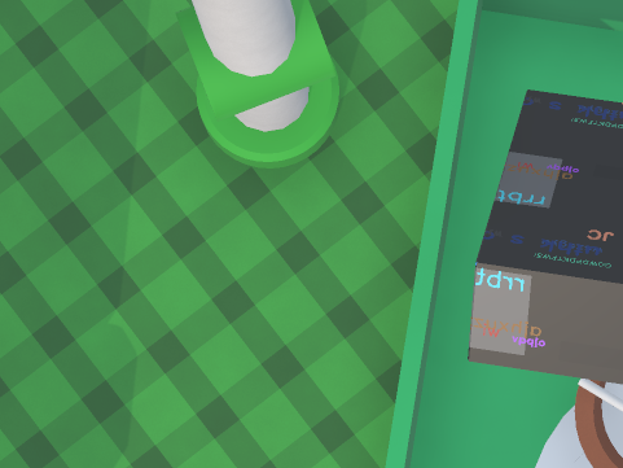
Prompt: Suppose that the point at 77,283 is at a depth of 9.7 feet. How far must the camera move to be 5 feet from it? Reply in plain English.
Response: It works out to 4.7 feet.

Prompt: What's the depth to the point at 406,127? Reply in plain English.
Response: 9.7 feet.

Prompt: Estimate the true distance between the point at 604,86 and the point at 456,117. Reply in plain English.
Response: I get 1 foot.

